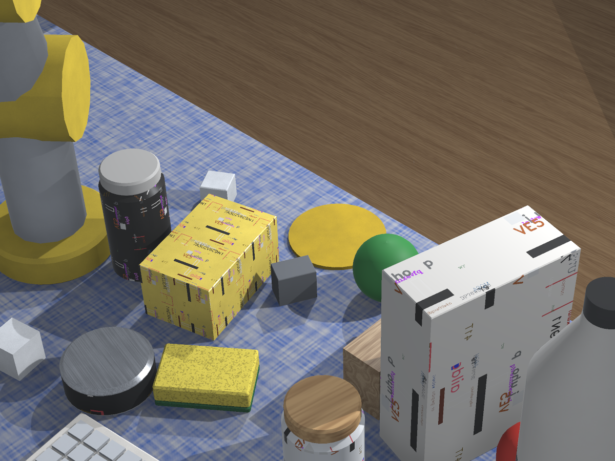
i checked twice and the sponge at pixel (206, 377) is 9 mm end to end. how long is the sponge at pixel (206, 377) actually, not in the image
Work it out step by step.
9 mm can't be right, so I'll go by the picture.
Depth ≈ 109.0 cm
Opposite edges: (156, 373), (256, 381)
Apparent size = √((256 − 156)² + (381 − 373)²) = 100 px
Focal length ≈ 1220 px
Actual size = depth × apparent size / focal length = 109.0 × 100 / 1220 = 8.9 cm
